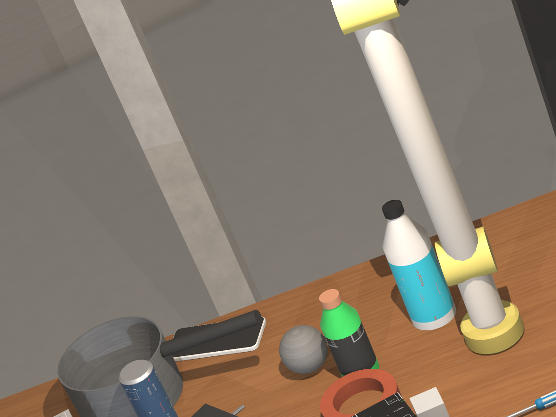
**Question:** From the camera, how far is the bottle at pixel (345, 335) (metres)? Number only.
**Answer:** 2.8

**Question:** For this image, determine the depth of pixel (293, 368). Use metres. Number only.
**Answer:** 2.88

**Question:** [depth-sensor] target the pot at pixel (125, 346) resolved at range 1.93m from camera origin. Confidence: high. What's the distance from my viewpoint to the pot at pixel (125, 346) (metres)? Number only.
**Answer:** 1.93

